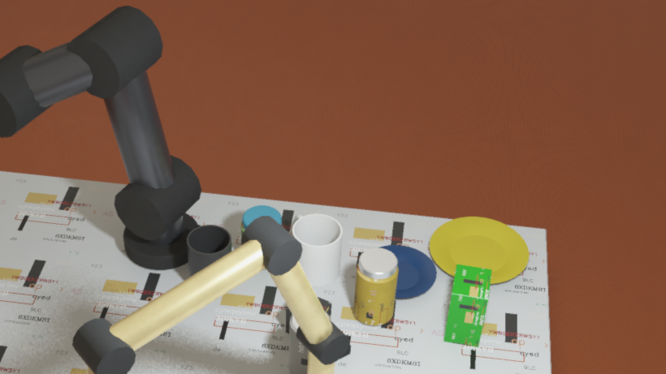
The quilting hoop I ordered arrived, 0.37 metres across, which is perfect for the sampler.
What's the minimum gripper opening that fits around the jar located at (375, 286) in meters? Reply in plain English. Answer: 0.07 metres or so.
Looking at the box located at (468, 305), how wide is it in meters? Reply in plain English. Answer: 0.06 metres wide.
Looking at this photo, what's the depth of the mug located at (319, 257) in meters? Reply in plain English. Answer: Approximately 1.87 metres.
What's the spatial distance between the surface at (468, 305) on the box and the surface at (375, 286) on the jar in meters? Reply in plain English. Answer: It's about 0.16 metres.
